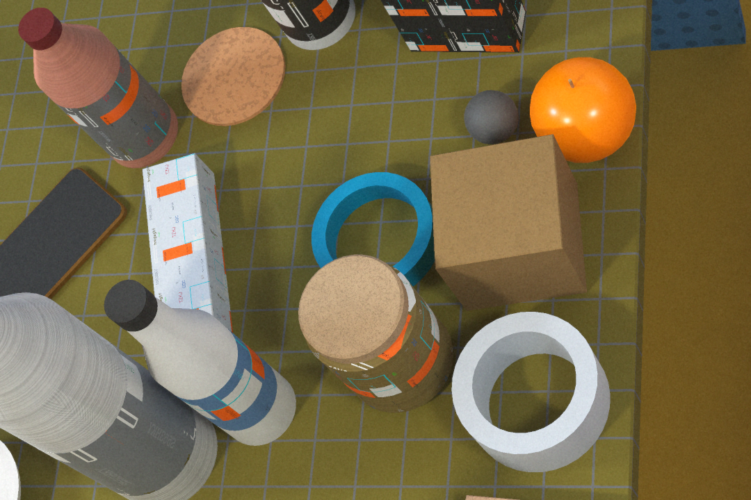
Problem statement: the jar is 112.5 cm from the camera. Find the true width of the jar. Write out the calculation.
Depth ≈ 112.5 cm (your figure)
Opposite edges: (335, 374), (417, 292)
Size in the image = √((417 − 335)² + (374 − 292)²) = 116 px
Focal length ≈ 1600 px
Real size = depth × size in the image ÷ focal length = 112.5 × 116 ÷ 1600 = 8.2 cm
